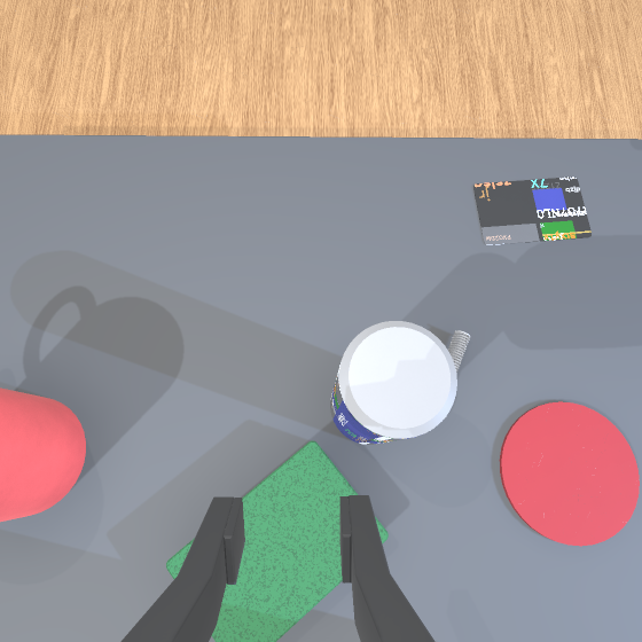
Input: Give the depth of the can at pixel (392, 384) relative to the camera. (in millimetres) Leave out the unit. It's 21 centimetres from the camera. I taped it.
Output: 210
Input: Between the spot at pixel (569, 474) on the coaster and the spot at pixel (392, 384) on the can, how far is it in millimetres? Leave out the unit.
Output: 195
